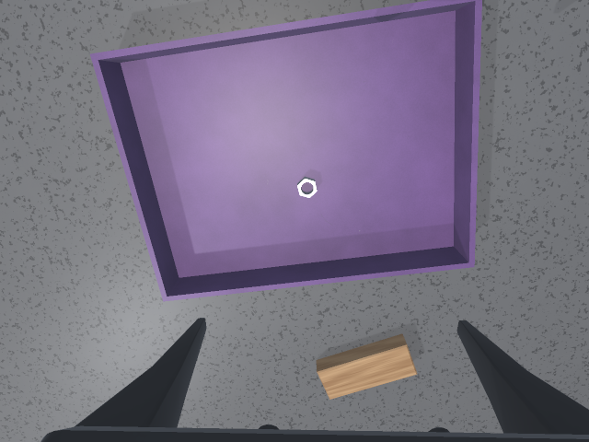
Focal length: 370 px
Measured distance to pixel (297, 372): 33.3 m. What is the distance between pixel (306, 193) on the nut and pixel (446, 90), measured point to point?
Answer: 11.5 centimetres
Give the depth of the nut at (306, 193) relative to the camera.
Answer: 26.8 centimetres
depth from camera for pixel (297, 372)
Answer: 33.3 m can't be right. It looks like about 33.3 centimetres.
